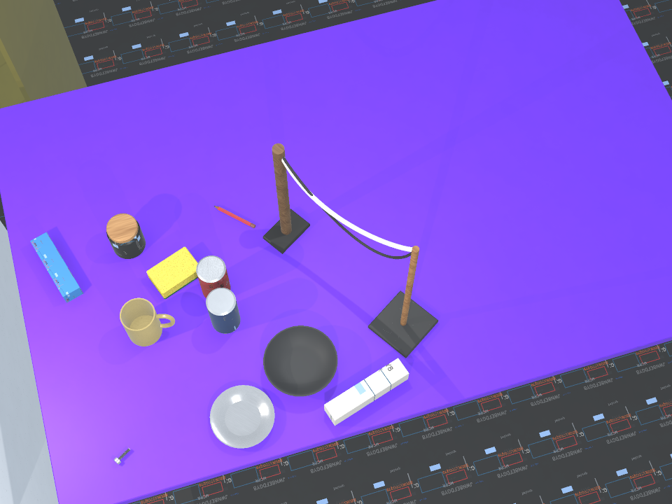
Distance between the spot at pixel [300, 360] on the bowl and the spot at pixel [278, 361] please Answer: Around 0.05 metres
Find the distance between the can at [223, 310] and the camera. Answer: Around 2.2 metres
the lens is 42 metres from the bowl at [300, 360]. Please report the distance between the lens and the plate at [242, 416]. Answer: Around 2.23 metres
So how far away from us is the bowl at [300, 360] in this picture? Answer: About 2.28 metres, going by the photo. Is 42 metres a typo?
